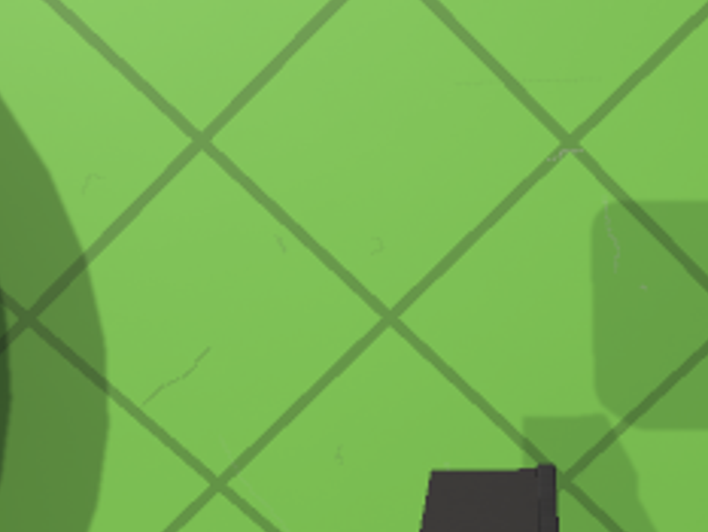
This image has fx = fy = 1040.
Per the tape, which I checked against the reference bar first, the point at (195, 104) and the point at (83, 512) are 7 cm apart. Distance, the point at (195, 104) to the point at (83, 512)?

7 cm

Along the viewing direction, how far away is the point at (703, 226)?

roughly 15.8 cm

